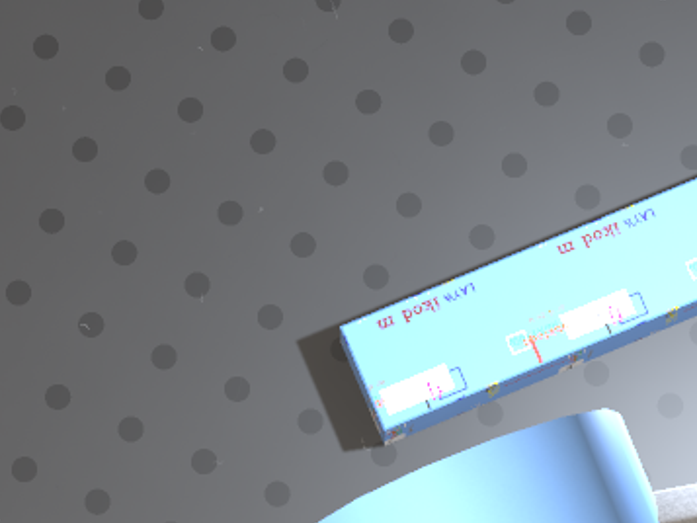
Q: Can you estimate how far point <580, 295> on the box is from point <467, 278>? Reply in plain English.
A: 0.04 metres or so.
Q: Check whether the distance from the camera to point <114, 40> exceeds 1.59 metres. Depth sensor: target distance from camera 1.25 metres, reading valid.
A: no
